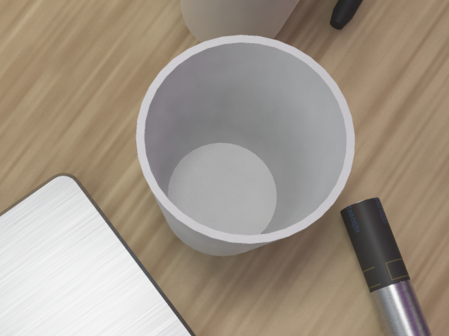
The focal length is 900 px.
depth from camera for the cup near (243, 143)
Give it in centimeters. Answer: Roughly 41.3 cm.
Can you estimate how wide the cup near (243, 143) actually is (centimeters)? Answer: 7.9 cm wide.
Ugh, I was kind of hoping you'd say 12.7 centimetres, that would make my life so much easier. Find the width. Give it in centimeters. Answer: Something like 7.9 cm.
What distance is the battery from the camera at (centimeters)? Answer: Roughly 39 cm.
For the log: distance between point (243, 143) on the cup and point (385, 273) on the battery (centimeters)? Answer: About 8.6 cm apart.
